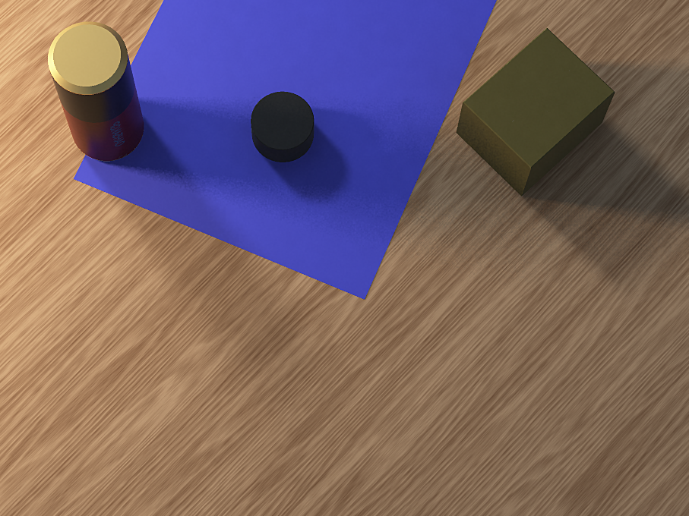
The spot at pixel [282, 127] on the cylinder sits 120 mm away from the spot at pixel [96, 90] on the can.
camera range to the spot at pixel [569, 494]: 925 mm
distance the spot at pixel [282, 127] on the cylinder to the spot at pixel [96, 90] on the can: 120 mm
